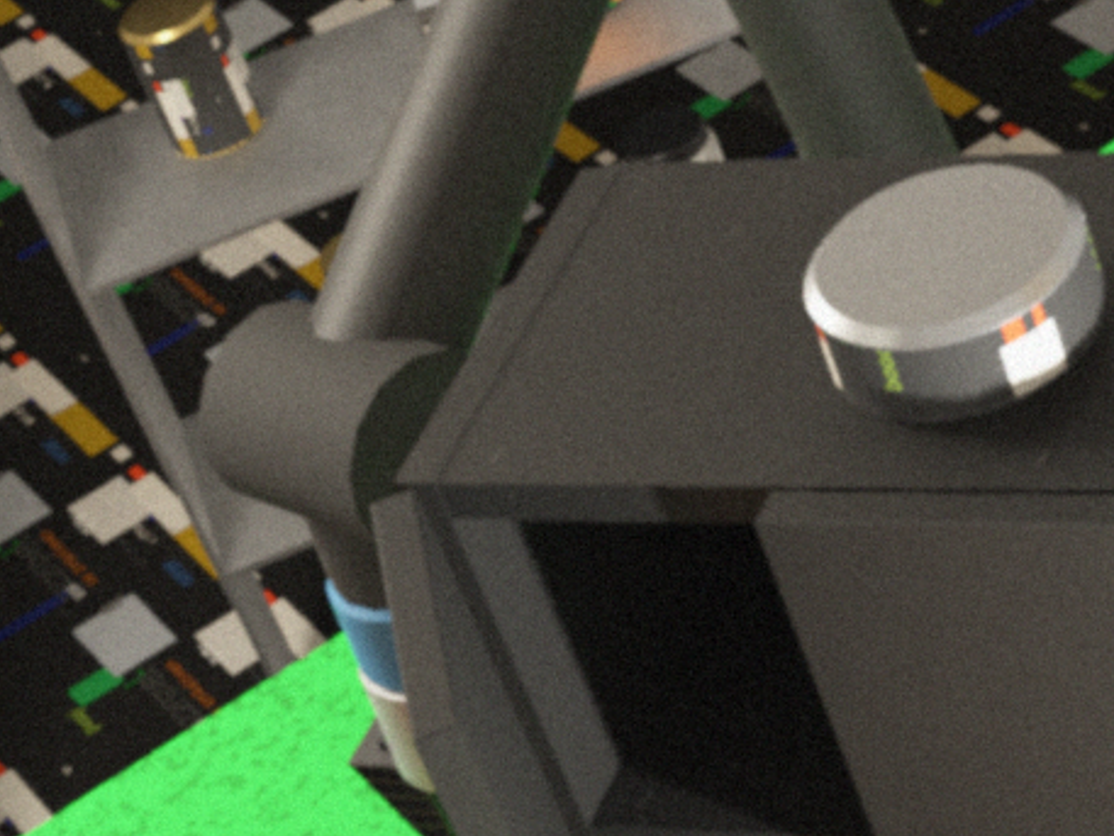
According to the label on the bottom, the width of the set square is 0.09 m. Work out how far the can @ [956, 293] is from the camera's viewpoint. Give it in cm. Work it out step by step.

True span ≈ 8.4 cm
Opposite edges: (819, 339), (1094, 247)
Span in pixels = √((1094 − 819)² + (339 − 247)²) = 290 px
Focal length ≈ 4260 px
Depth = focal length × true span / span in pixels = 4260 × 8.4 / 290 = 123.4 cm
